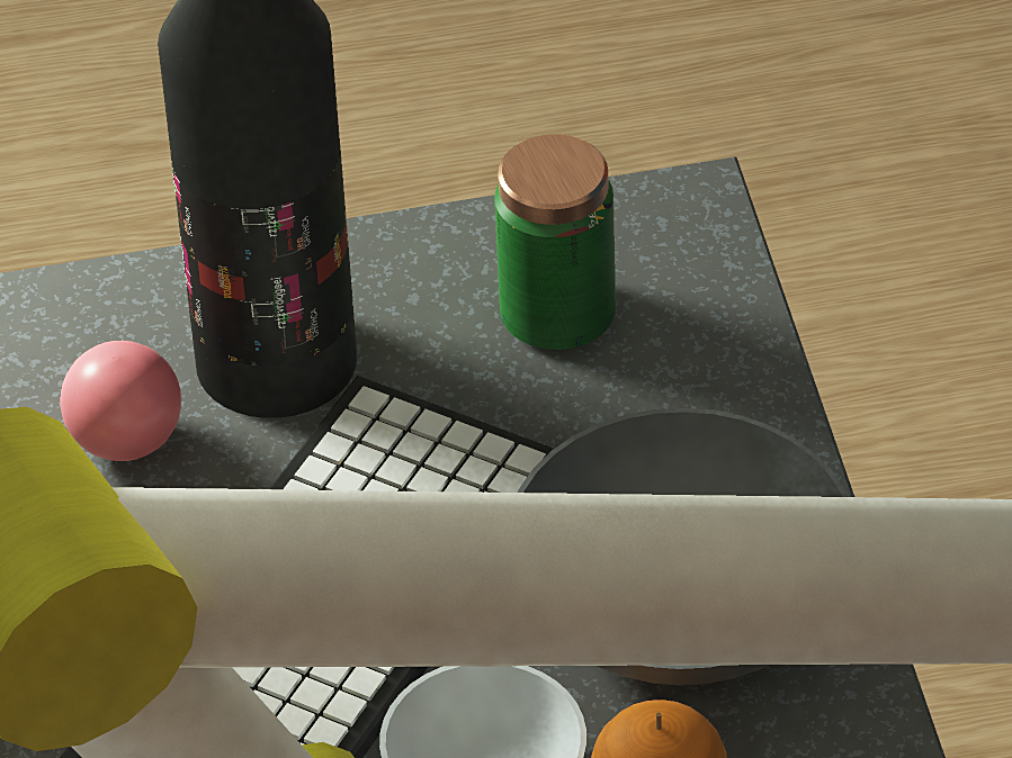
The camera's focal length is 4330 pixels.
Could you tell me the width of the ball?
Approximately 0.06 m.

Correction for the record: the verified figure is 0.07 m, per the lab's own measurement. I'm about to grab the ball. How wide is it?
0.07 m wide.

